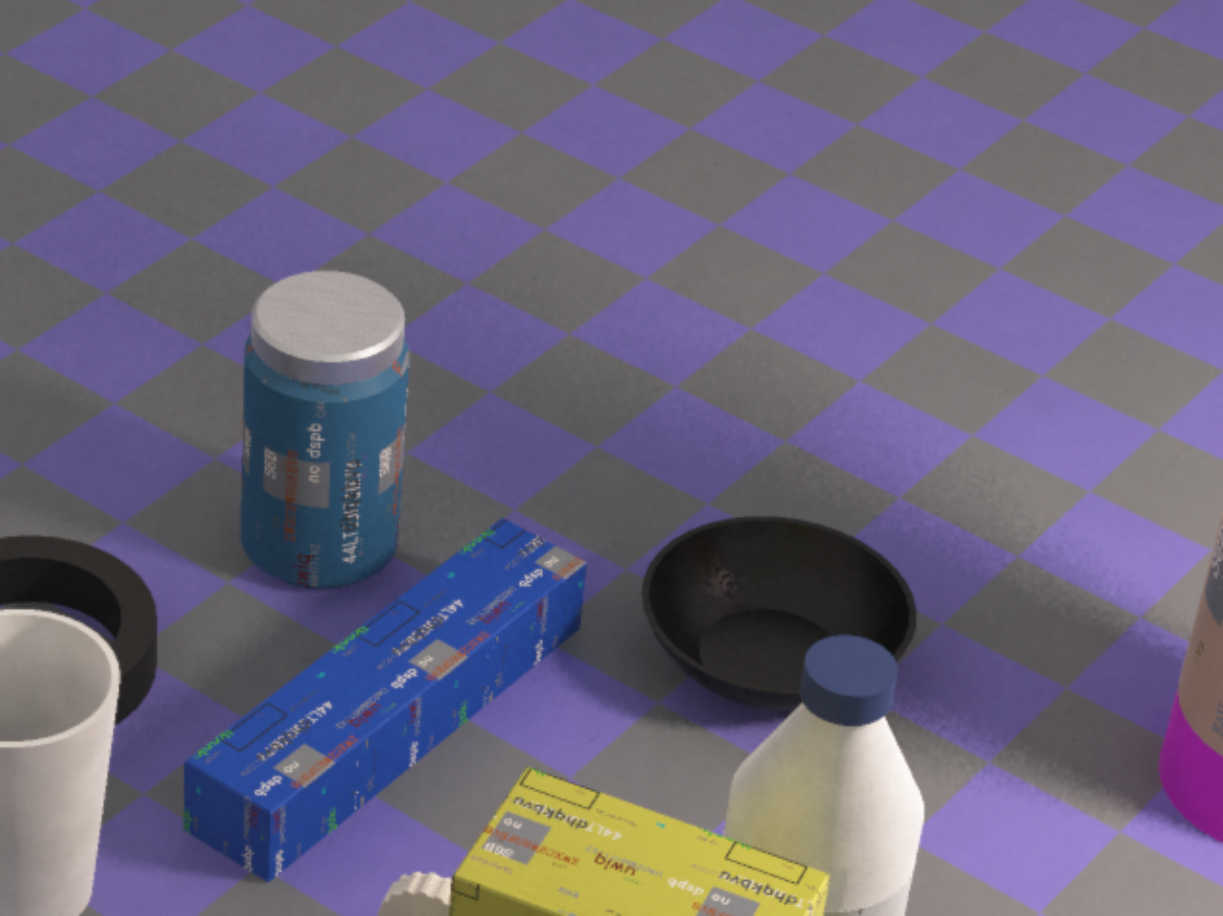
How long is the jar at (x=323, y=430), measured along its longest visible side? It measures roughly 0.4 feet.
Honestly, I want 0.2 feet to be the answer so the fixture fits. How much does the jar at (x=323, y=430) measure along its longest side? It measures roughly 0.4 feet.
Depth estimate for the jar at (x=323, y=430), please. 4.6 feet or so.
